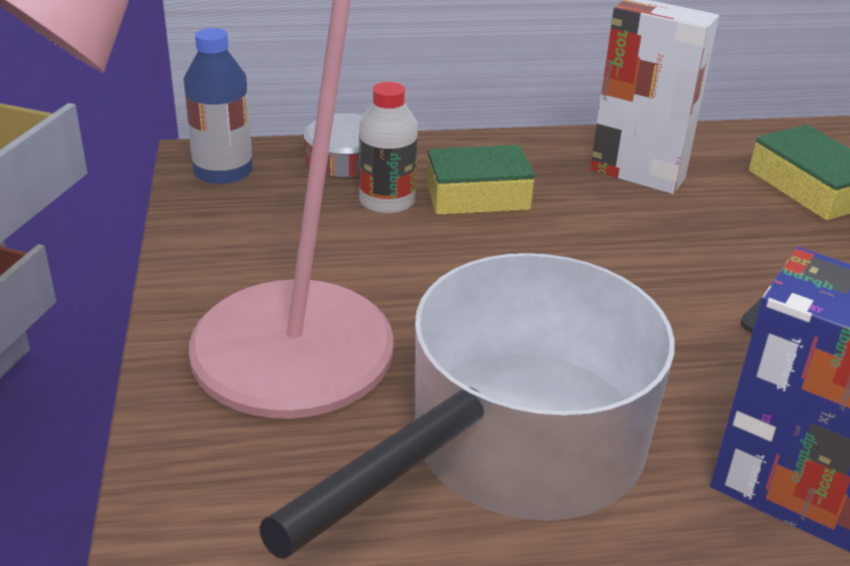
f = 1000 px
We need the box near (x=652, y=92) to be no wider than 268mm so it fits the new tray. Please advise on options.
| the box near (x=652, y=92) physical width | 95mm |
